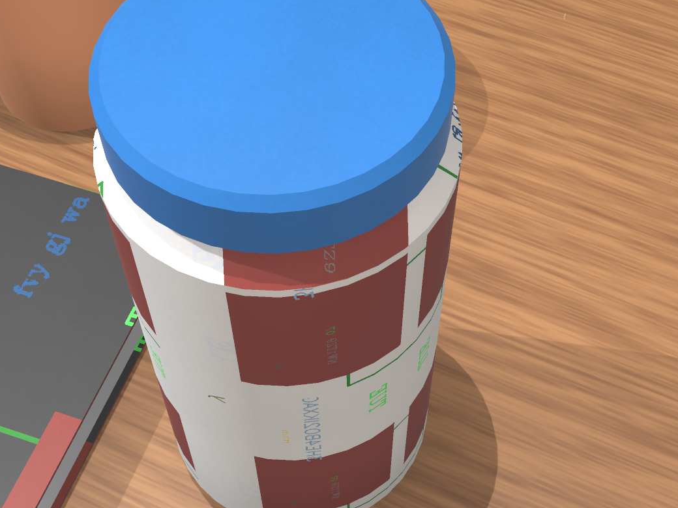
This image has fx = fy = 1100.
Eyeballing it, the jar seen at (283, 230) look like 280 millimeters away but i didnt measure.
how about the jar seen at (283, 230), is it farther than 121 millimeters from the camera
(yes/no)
Yes
